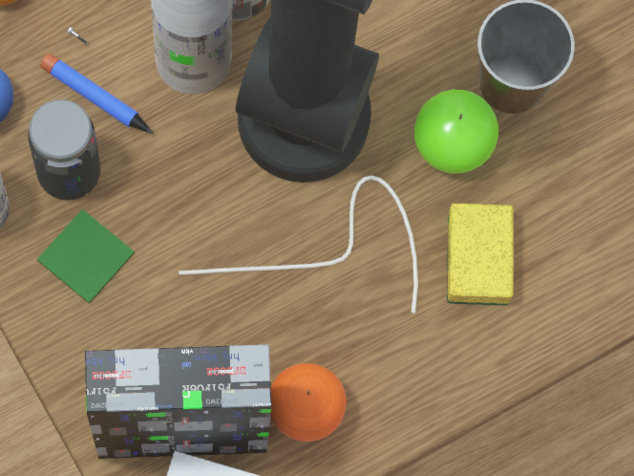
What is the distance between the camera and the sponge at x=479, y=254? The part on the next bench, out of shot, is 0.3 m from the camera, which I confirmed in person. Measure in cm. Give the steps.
Physical span ≈ 6.1 cm
Endpoints: (448, 254), (512, 254)
Apparent span = 512 - 448 = 64 px
Focal length ≈ 2220 px
Depth = focal length × physical span / apparent span = 2220 × 6.1 / 64 = 211.6 cm
